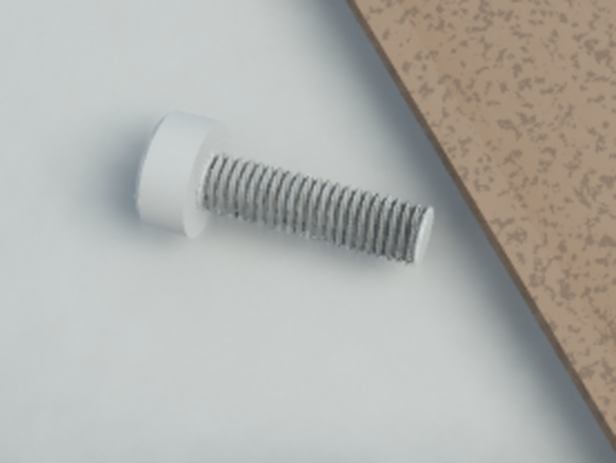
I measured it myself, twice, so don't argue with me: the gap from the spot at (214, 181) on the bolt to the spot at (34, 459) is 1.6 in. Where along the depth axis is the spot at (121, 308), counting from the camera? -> The camera is 6.4 in from the spot at (121, 308).
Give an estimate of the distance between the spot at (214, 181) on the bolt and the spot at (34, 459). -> I'll go with the given 1.6 in.
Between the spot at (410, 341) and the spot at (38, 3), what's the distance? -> I get 2.7 in.
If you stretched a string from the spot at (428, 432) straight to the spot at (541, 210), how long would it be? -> I get 1.2 in.
